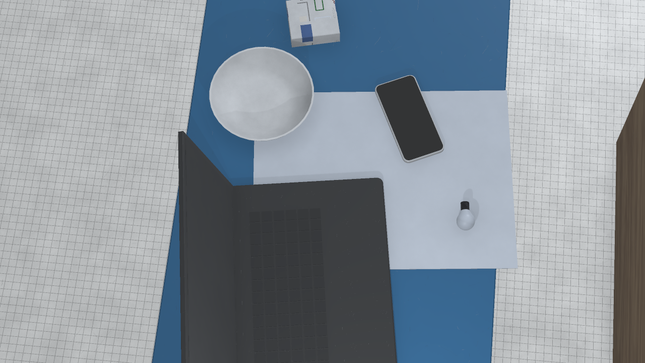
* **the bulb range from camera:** 2.1 metres
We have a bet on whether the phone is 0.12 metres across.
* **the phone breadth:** 0.07 metres
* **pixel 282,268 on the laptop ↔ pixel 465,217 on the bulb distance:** 0.29 metres
